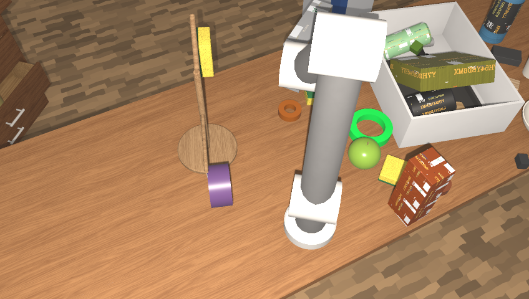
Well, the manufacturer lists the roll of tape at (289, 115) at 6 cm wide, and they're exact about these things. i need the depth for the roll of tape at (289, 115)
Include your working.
Real span ≈ 6.0 cm (as stated)
Endpoints: (278, 110), (300, 110)
Span in pixels = 300 - 278 = 22 px
Focal length ≈ 460 px
Depth = focal length × real span / span in pixels = 460 × 6.0 / 22 = 125.5 cm
